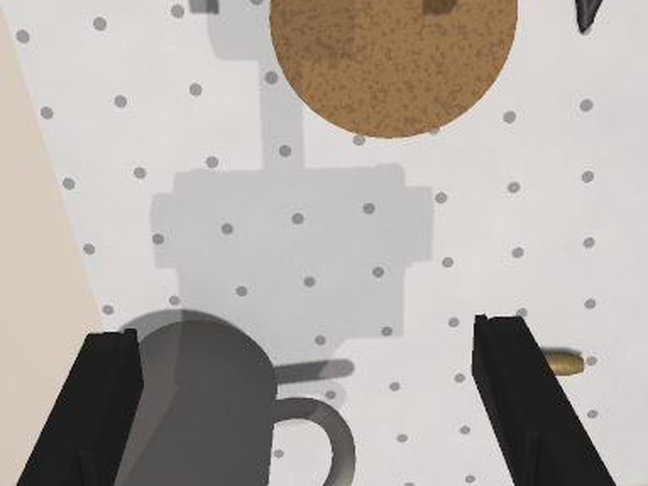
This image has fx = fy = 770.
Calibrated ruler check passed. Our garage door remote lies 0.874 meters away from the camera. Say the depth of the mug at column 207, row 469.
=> About 0.277 meters.
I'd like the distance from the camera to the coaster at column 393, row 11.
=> About 0.298 meters.
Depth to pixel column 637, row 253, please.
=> About 0.347 meters.
